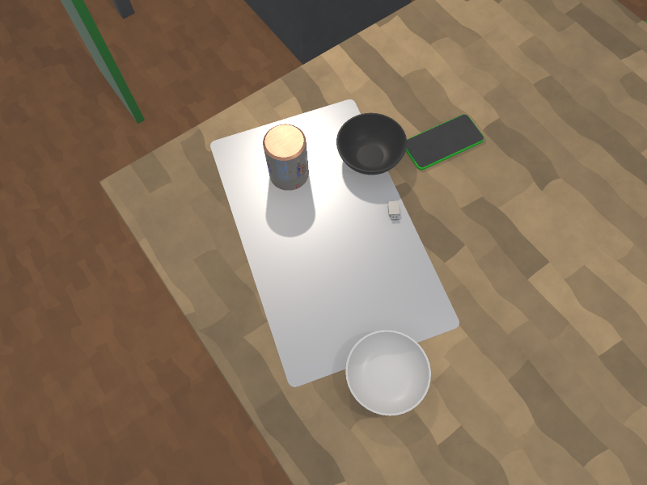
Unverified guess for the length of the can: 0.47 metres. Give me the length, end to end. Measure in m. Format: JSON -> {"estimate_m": 0.123}
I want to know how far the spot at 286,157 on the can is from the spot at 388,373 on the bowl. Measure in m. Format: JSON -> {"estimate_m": 0.391}
